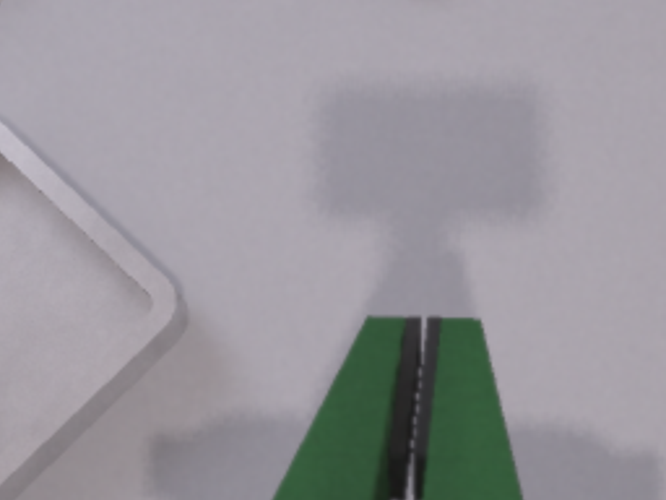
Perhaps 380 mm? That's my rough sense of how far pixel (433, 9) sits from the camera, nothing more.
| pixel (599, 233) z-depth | 336 mm. |
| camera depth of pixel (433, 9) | 382 mm. |
